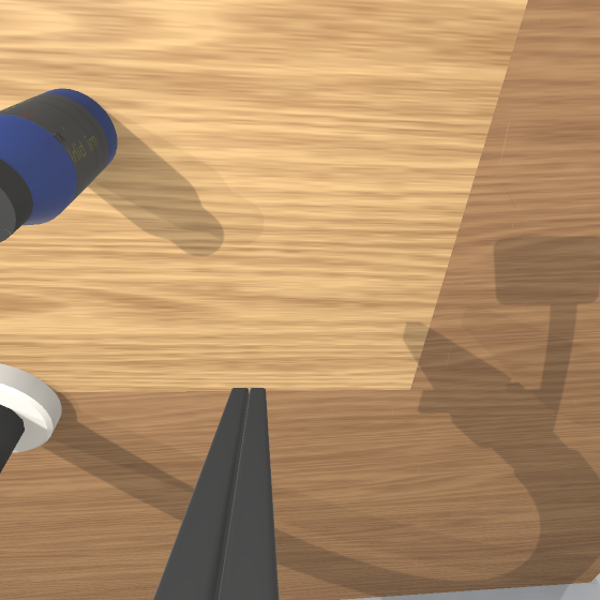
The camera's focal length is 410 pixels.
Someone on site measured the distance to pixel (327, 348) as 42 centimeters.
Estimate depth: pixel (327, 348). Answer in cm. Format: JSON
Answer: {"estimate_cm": 42}
